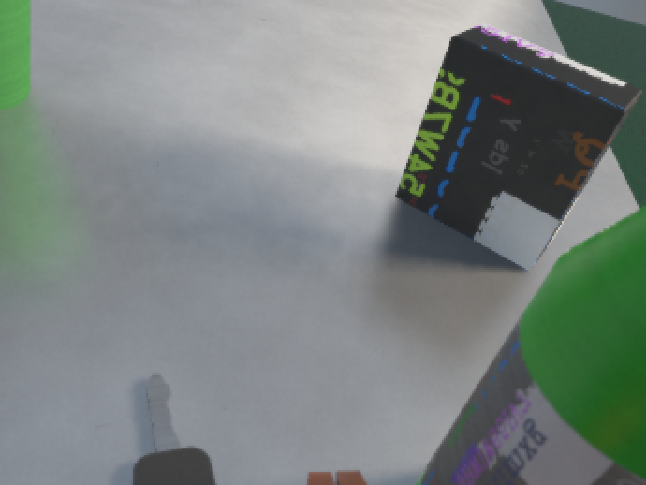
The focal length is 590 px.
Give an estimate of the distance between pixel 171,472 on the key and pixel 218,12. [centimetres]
34.2 centimeters.

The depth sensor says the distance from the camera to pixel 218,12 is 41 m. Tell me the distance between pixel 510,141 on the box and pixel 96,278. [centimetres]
16.1 centimeters.

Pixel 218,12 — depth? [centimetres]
41 m can't be right. It looks like about 41 centimeters.

